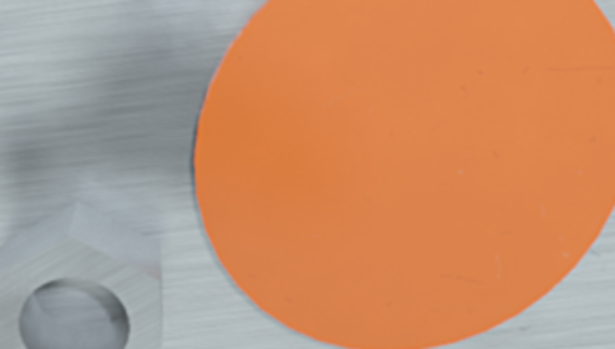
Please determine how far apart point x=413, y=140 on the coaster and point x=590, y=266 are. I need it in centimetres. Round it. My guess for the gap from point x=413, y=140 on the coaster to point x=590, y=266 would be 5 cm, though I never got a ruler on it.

6 cm

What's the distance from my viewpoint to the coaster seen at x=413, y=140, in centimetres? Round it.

19 cm

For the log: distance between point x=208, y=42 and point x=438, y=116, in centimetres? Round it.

5 cm

